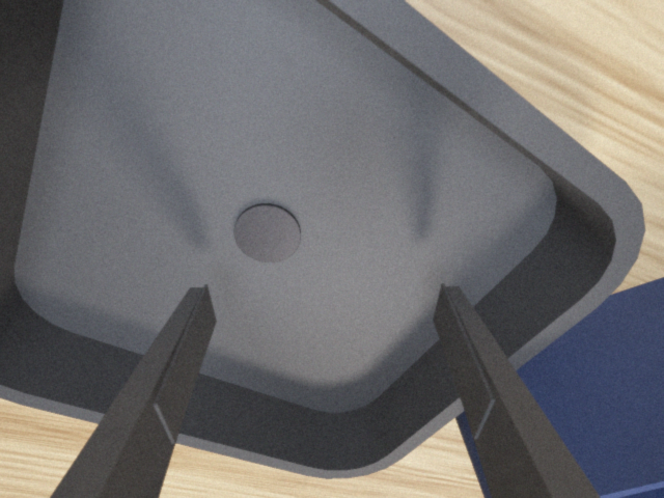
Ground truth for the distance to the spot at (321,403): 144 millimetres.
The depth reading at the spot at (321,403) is 144 millimetres.
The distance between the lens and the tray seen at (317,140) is 87 millimetres.
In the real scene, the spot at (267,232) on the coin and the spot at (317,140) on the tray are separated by 29 millimetres, point to point.
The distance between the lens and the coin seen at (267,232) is 99 millimetres.
